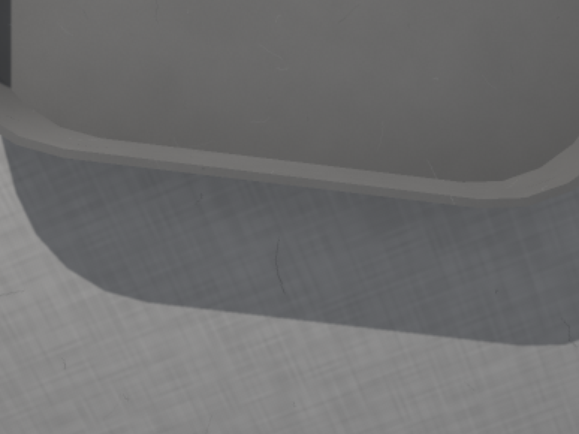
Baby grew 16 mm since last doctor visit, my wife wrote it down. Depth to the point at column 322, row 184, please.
223 mm

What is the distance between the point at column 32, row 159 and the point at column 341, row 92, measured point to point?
126 mm

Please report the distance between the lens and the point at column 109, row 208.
269 mm

